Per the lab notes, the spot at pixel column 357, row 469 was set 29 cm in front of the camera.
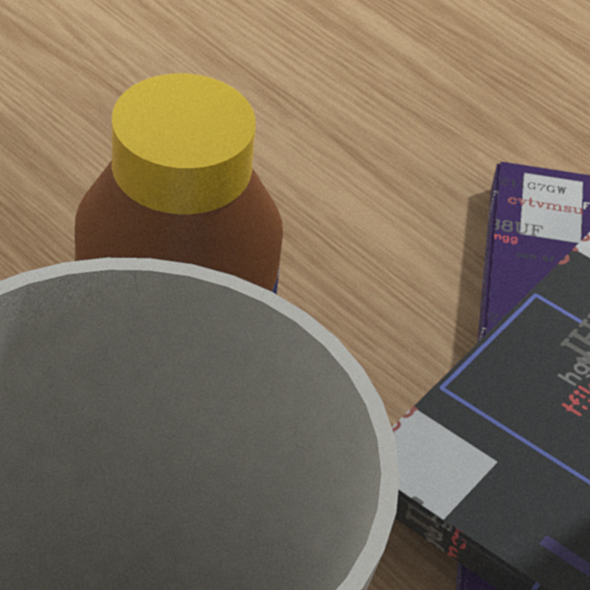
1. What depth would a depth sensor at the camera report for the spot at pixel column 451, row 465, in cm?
39.3 cm
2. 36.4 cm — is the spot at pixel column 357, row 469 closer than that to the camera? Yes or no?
Yes
